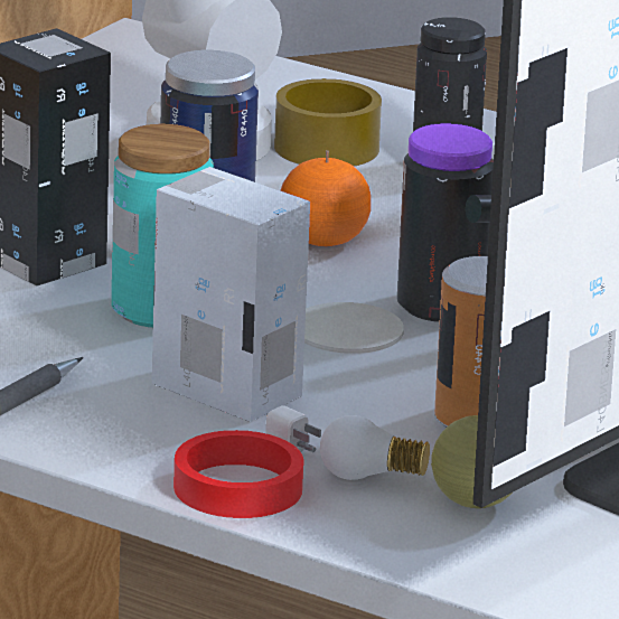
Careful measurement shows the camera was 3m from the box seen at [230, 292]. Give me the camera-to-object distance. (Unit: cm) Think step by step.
Depth ≈ 300.0 cm (as stated)
There's nothing to calculate: the depth is 300.0 cm.
